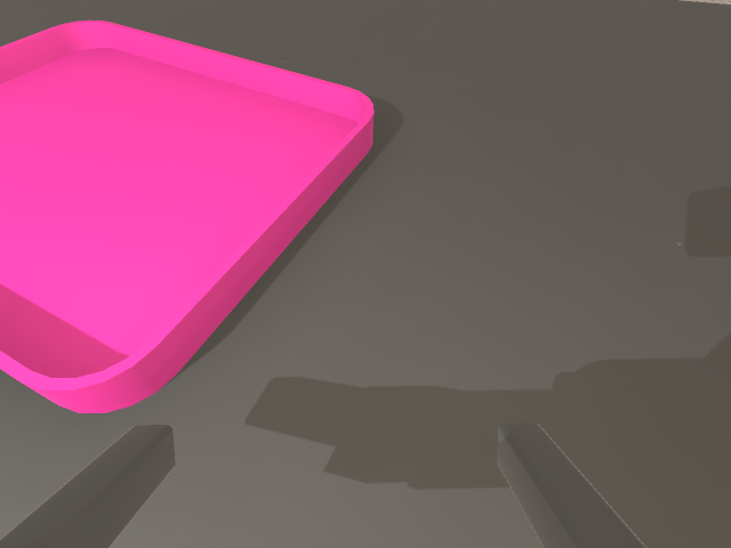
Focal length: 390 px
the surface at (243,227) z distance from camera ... 22 cm
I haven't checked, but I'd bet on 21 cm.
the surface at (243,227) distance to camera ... 22 cm
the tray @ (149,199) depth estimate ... 23.3 cm
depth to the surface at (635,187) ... 25.4 cm
